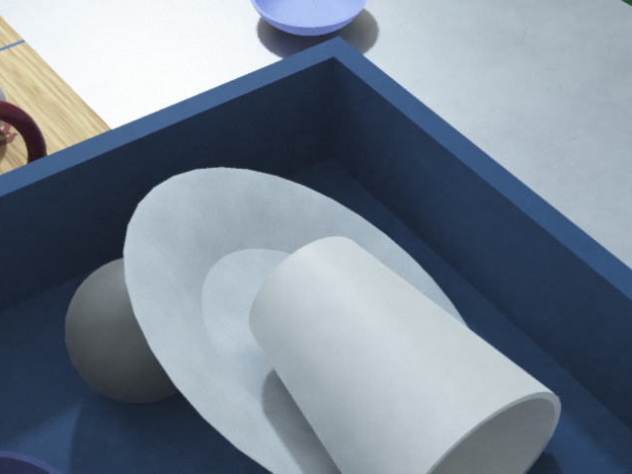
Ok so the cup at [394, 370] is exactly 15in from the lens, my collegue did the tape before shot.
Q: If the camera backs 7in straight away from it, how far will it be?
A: 22in
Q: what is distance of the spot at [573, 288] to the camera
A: About 19in
